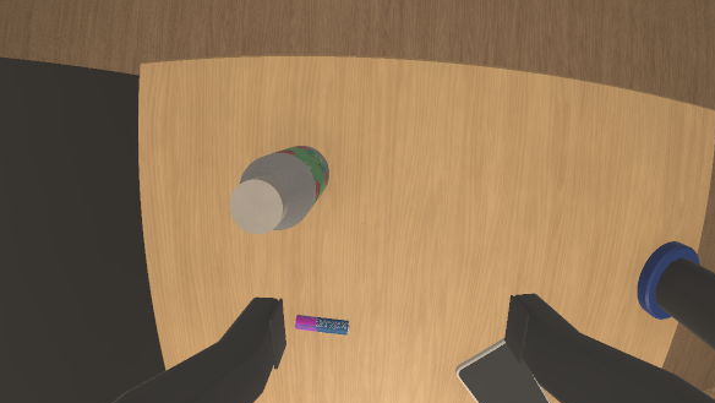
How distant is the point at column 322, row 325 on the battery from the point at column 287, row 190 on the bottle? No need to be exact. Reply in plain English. They're about 18cm apart.
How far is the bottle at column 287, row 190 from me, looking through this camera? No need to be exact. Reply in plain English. I'd say 22cm.
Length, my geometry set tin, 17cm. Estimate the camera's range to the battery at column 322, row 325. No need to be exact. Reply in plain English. Approximately 35cm.
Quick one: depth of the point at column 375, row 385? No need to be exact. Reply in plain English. Maybe 38cm.
